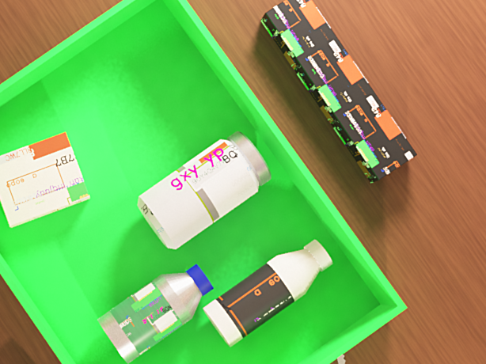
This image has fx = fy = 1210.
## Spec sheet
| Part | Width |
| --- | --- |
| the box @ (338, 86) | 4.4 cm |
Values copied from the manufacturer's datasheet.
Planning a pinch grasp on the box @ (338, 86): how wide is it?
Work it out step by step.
Real size ~ 4.4 cm (your figure)
No estimate is needed, so the answer is 4.4 cm.
